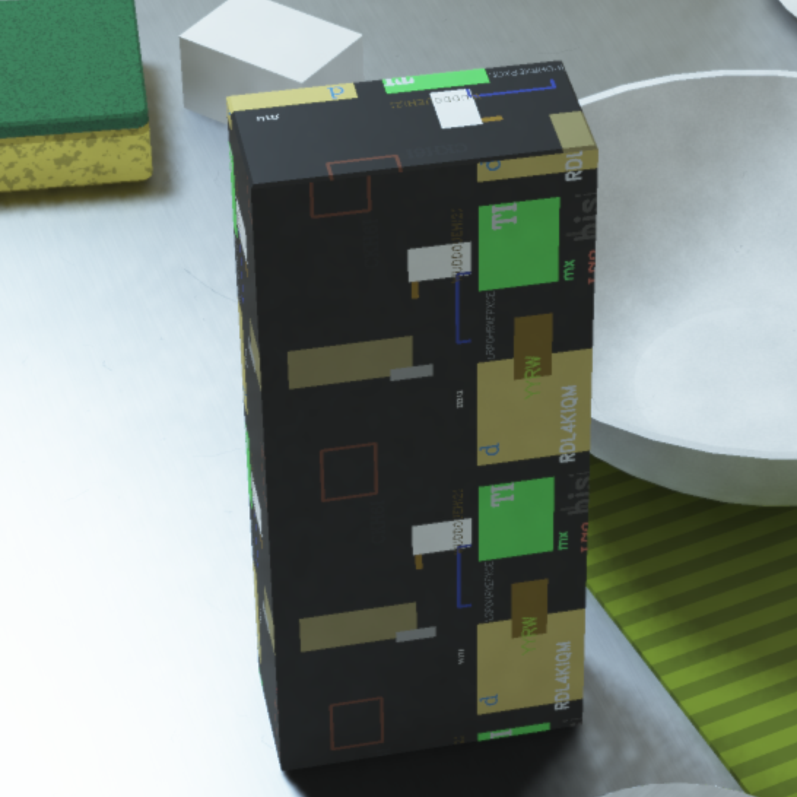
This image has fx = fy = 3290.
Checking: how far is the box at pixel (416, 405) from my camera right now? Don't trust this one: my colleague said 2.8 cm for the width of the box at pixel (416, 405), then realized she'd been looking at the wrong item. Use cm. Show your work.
Real size ≈ 8.3 cm
Opposite edges: (246, 425), (590, 406)
Size in pixels = √((590 - 246)² + (425 - 406)²) = 345 px
Depth = focal length × real size / size in pixels = 3290 × 8.3 / 345 = 79.2 cm
